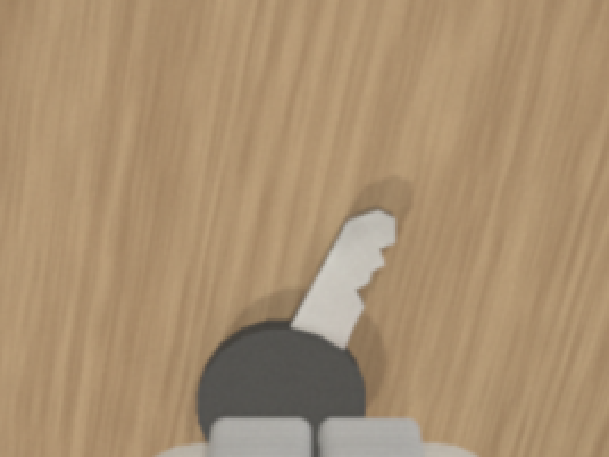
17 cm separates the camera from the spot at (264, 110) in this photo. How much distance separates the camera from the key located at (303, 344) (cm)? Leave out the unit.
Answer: 18
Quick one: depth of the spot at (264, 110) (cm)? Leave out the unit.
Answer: 17
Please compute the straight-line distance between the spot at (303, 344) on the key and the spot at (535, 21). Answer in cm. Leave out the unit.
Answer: 6.5
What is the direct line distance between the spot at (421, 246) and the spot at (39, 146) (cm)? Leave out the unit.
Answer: 6.5
